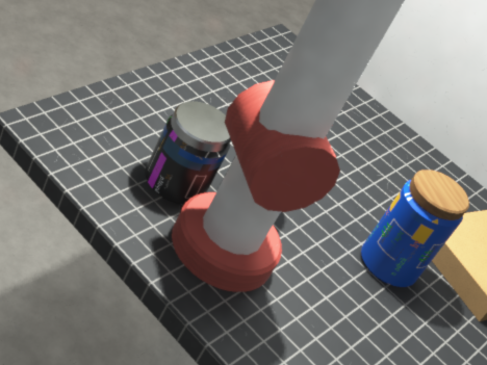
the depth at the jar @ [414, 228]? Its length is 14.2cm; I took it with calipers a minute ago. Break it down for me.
True size ≈ 14.2 cm (given)
Endpoints: (379, 279), (450, 178)
Size in the image = √((450 - 379)² + (279 - 178)²) = 123 px
Focal length ≈ 920 px
Distance from the camera = focal length × true size / size in the image = 920 × 14.2 / 123 = 106.2 cm
